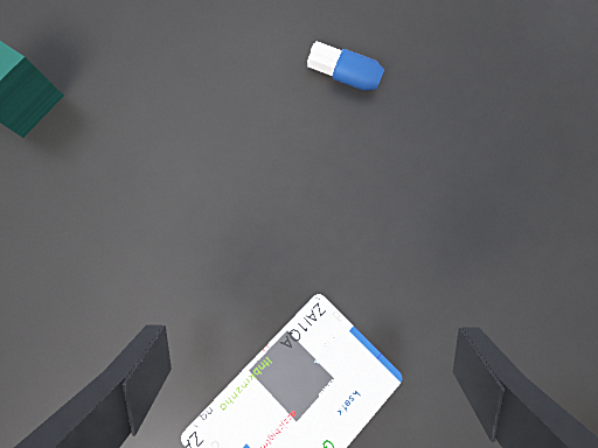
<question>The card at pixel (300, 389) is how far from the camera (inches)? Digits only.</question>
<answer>6.3</answer>
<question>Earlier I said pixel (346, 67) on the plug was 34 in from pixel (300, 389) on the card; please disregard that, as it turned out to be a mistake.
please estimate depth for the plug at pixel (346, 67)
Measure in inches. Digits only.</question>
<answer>7.4</answer>
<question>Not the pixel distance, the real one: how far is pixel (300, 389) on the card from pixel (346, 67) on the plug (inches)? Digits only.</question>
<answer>6.2</answer>
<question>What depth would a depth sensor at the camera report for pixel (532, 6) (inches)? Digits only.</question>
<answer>8.5</answer>
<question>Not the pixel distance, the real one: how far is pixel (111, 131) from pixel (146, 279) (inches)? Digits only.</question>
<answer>3.1</answer>
